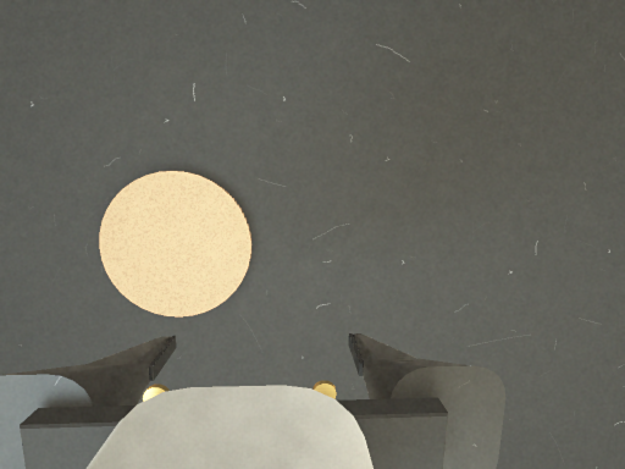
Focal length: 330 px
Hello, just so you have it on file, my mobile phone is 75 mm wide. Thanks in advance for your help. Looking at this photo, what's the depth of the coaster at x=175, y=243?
Roughly 191 mm
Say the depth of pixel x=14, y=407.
Roughly 71 mm
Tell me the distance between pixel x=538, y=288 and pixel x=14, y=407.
Roughly 255 mm
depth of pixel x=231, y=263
Roughly 194 mm
